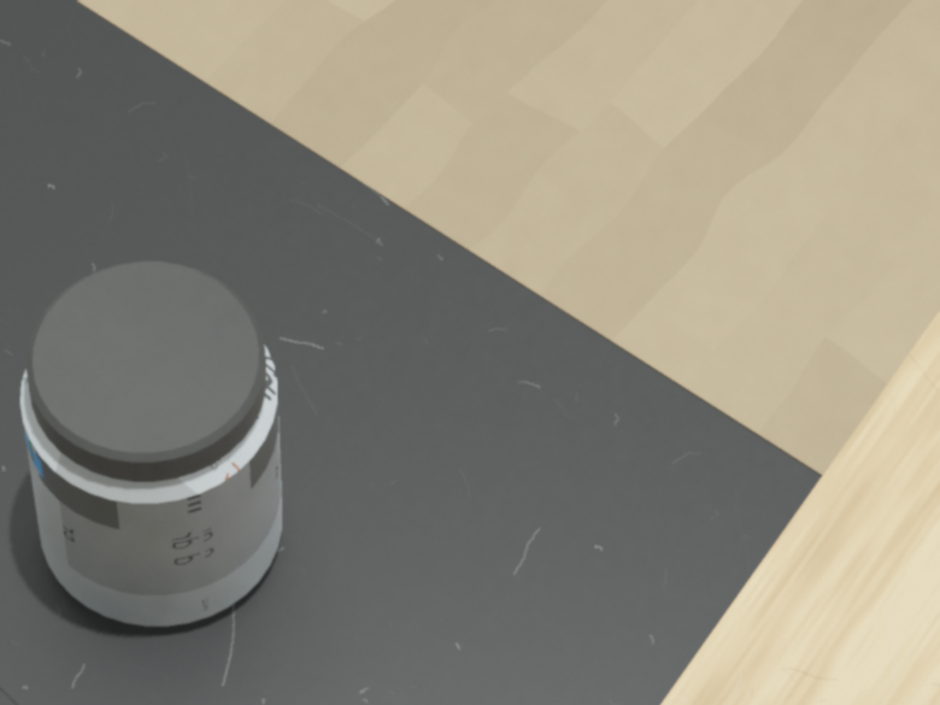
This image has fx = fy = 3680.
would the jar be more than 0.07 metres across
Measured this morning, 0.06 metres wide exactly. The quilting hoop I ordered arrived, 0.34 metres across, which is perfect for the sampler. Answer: Nope.
